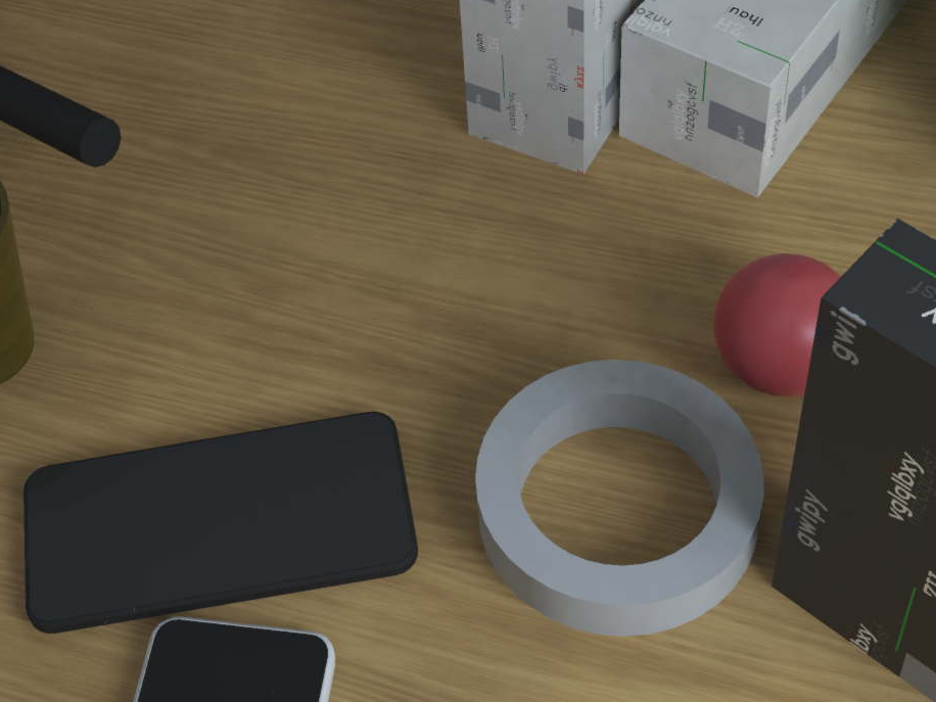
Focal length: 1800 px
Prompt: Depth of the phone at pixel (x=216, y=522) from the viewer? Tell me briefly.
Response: 701 millimeters, roughly.

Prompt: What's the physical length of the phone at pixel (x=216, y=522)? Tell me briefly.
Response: Probably 151 millimeters.

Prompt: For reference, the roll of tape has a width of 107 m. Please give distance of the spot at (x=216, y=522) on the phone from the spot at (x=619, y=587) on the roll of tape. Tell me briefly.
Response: Roughly 159 millimeters in a straight line.

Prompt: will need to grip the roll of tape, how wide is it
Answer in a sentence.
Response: About 107 millimeters, going by the photo. Is 107 m a typo?

